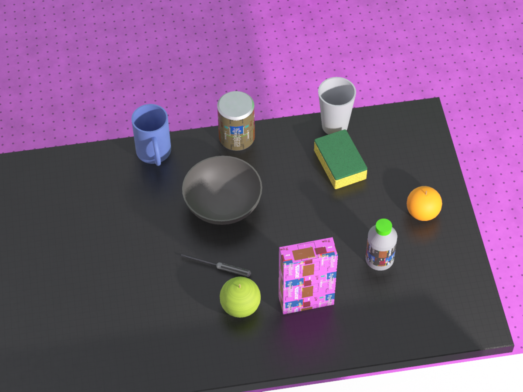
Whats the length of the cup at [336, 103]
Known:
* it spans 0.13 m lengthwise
The overall length of the cup at [336, 103] works out to 0.13 m.
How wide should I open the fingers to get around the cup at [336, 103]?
The span of the cup at [336, 103] from edge to edge is 0.08 m.
